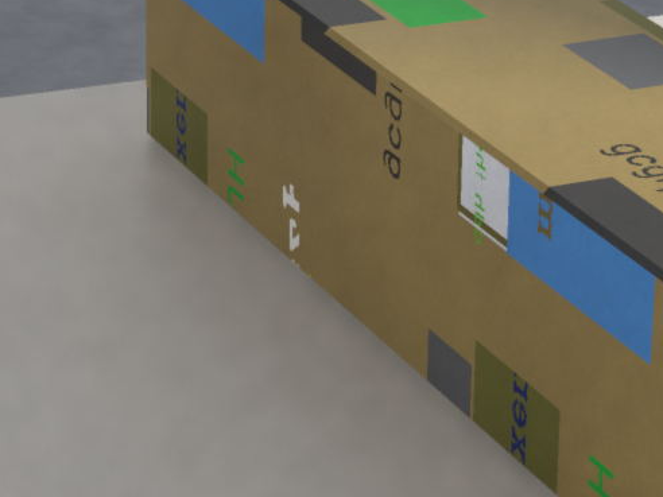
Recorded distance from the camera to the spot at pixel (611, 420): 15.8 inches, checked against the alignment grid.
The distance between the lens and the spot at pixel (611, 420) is 15.8 inches.
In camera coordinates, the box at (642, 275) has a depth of 15.3 inches.
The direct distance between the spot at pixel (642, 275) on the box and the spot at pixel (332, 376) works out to 2.8 inches.
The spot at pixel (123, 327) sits 18.3 inches from the camera.
